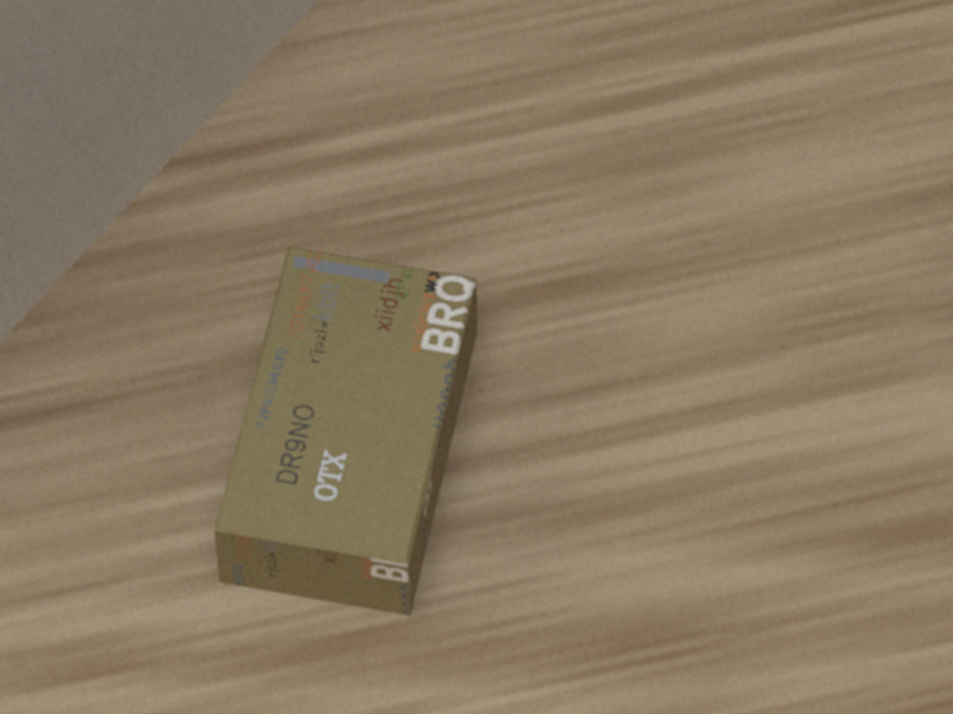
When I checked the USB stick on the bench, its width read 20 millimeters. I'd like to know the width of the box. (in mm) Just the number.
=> 44
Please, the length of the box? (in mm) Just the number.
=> 75
